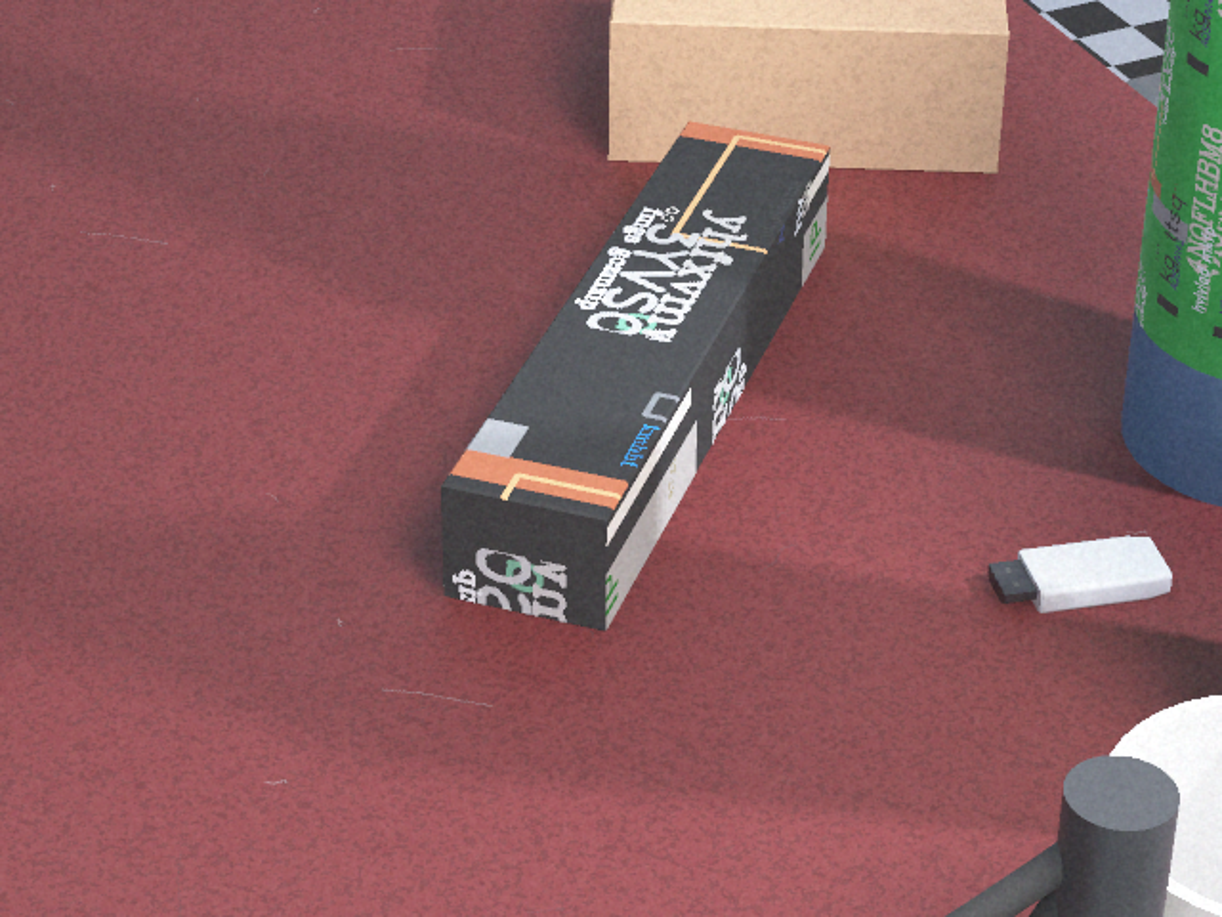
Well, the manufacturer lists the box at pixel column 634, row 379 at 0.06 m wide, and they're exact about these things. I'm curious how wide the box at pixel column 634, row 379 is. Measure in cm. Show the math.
True span = 6.0 cm (as stated)
There's nothing to calculate: the width is 6.0 cm.
